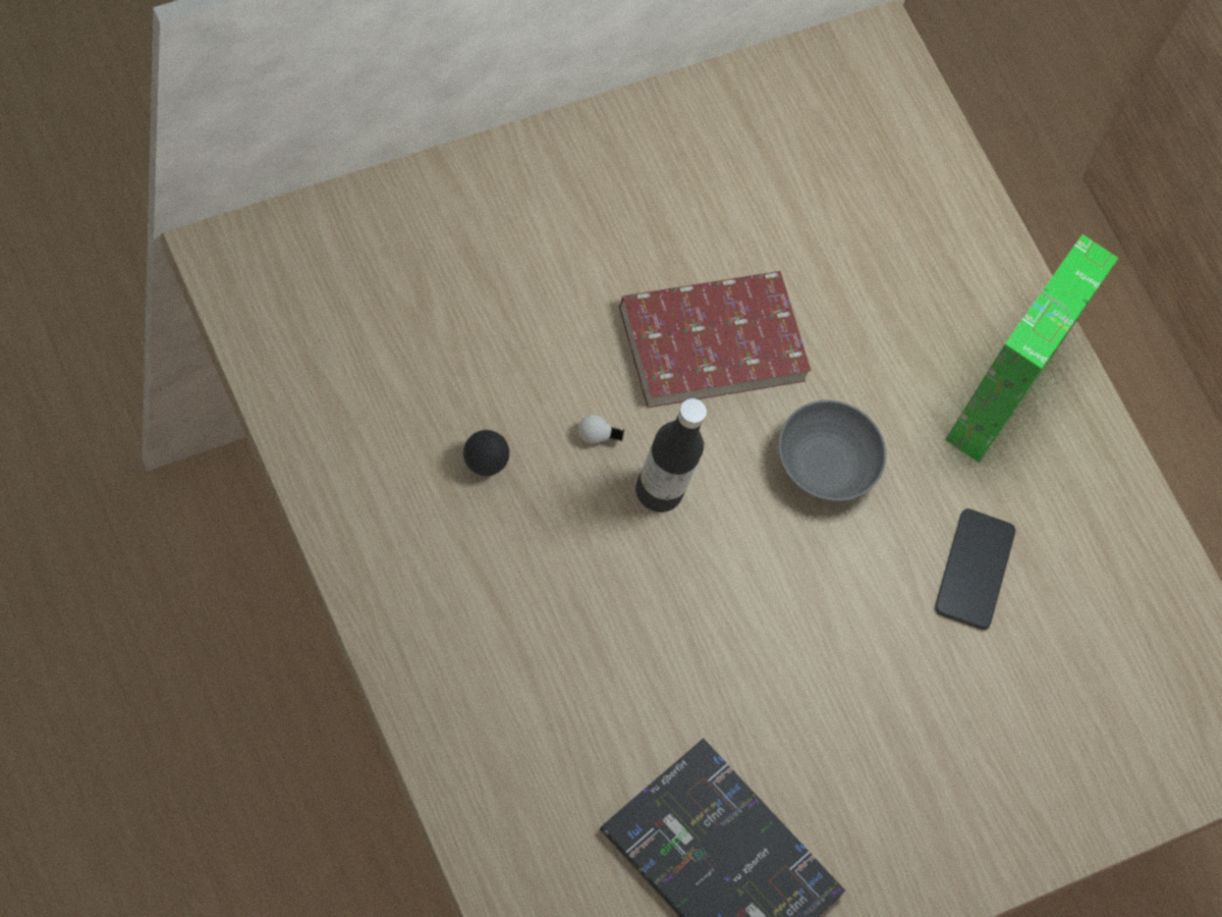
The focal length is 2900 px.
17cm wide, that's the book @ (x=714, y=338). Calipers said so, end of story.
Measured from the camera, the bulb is 403cm away.
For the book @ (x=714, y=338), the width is 17cm.
